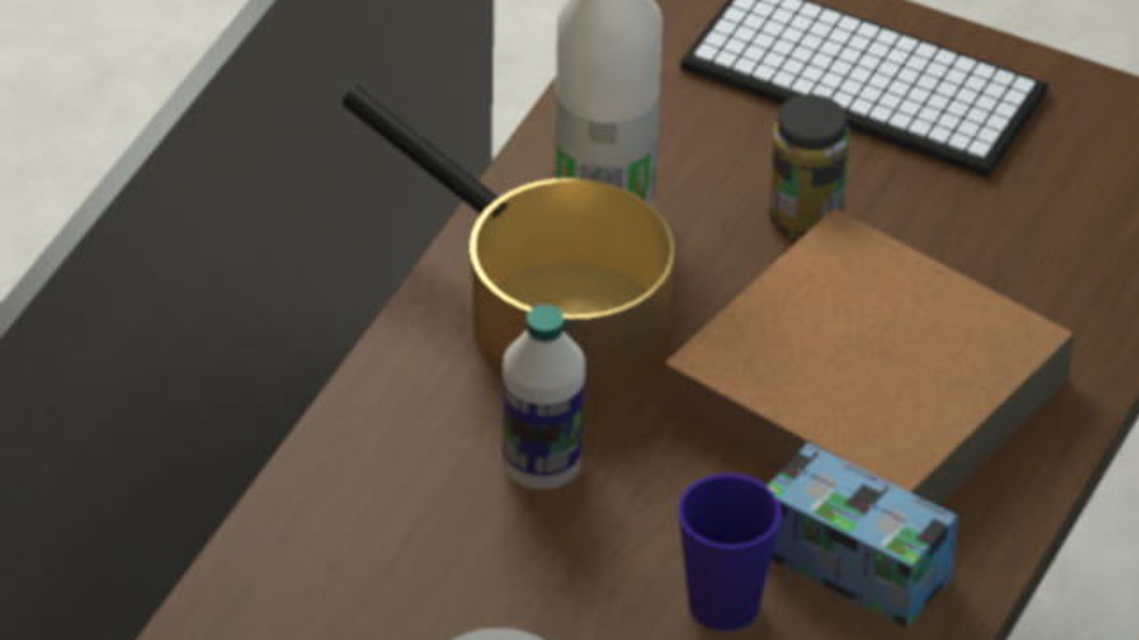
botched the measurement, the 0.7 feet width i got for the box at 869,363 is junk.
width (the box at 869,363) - 0.8 feet
